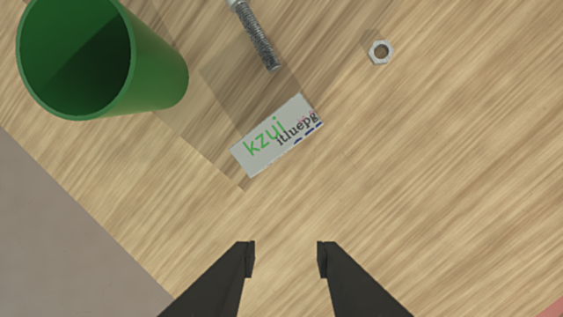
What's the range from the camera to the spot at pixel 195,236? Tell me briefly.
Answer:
Around 266 millimeters.
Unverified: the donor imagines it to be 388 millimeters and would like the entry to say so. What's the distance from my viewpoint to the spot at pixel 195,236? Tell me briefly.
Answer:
Close to 266 millimeters.
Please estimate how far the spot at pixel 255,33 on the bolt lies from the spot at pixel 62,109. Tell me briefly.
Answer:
Straight line: 139 millimeters.
